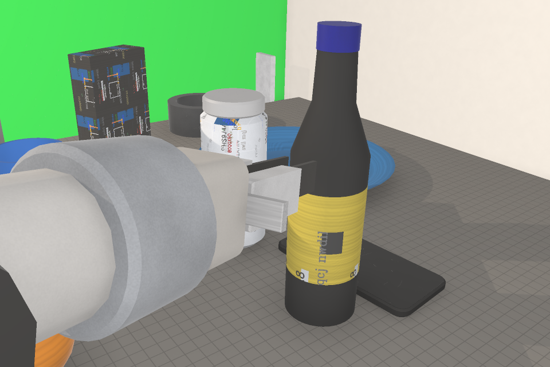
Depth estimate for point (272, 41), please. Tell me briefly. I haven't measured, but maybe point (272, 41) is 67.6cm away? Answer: Point (272, 41) has a depth from the camera of 402.8cm.
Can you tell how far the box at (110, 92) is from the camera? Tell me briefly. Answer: The depth of the box at (110, 92) is 63.8cm.
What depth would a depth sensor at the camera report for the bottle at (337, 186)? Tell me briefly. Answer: Along the camera's viewing axis, the bottle at (337, 186) is 36.7cm out.
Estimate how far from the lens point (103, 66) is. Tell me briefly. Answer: Along the camera's viewing axis, point (103, 66) is 62cm out.
